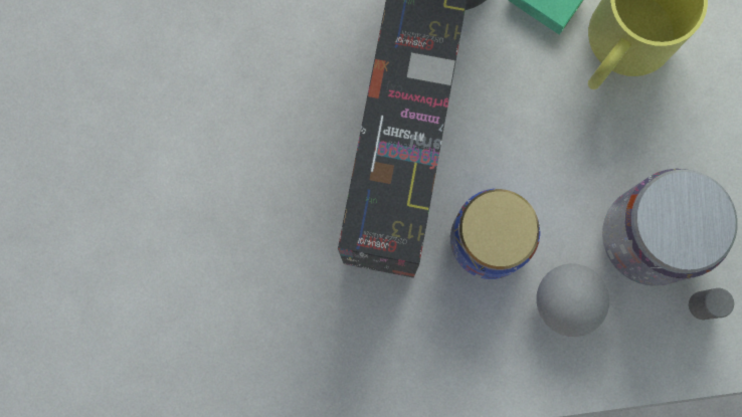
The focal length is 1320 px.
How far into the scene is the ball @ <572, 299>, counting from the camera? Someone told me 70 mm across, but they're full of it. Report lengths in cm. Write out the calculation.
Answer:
True size: about 5.5 cm
Edge pixels: (536, 299), (608, 299)
Apparent size = 608 - 536 = 72 px
Depth = focal length * true size / apparent size = 1320 * 5.5 / 72 = 100.8 cm
